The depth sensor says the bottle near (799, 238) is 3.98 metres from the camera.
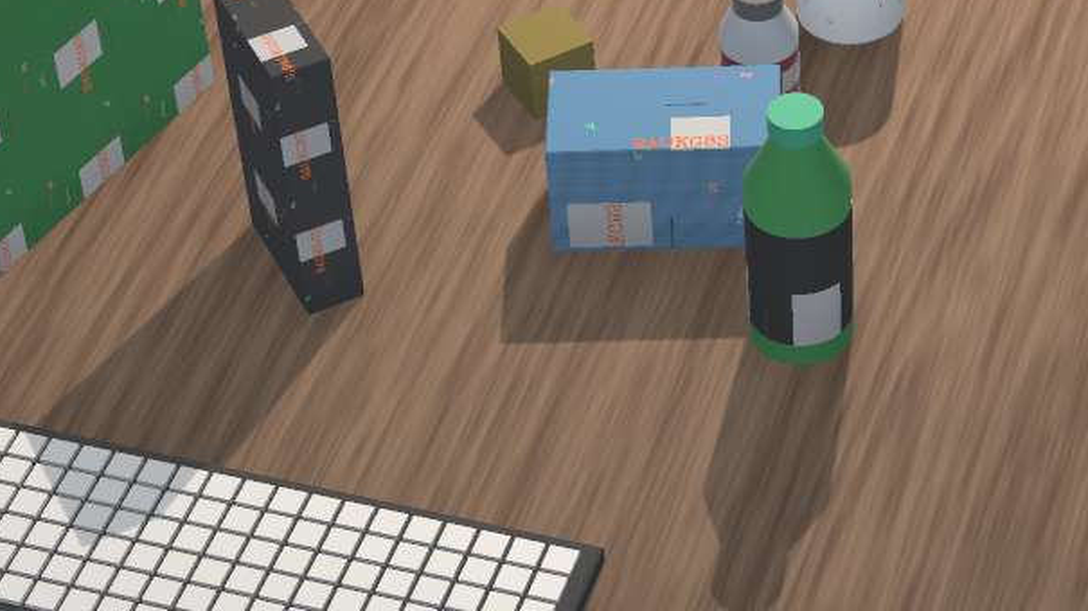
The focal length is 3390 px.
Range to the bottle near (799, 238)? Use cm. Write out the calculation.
Depth ~ 398.0 cm, as given
There's nothing to calculate: the depth is 398.0 cm.
